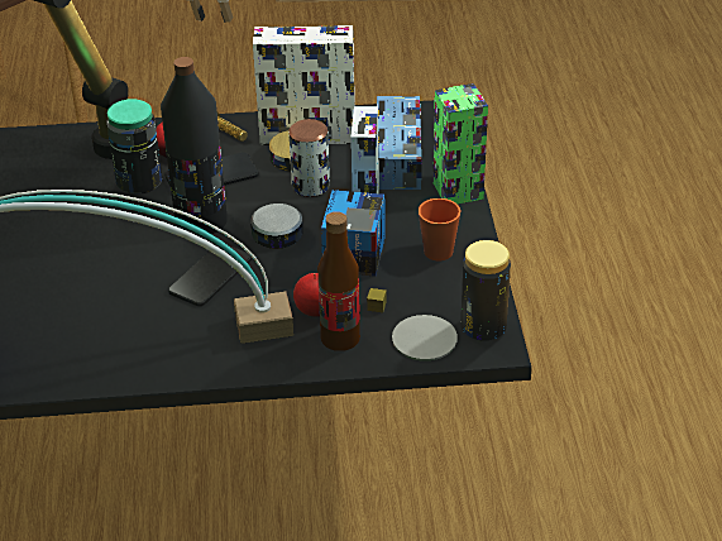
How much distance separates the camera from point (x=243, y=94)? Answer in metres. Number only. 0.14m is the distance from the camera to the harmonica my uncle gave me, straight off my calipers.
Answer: 3.81
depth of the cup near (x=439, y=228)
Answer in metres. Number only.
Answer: 2.26
